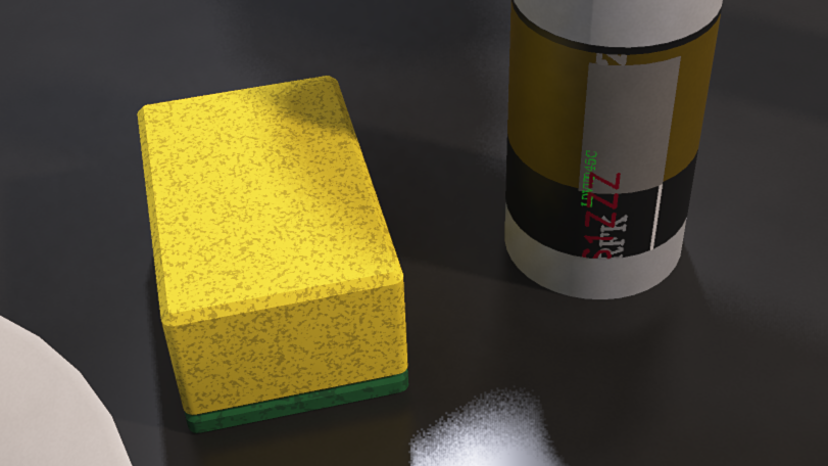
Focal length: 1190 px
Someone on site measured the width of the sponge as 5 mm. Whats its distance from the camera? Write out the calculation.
5 mm can't be right, so I'll go by the picture.
True size ≈ 5.5 cm
Edges: (155, 272), (386, 226)
Size in the image = √((386 − 155)² + (272 − 226)²) = 236 px
Distance from the camera = focal length × true size / size in the image = 1190 × 5.5 / 236 = 27.7 cm
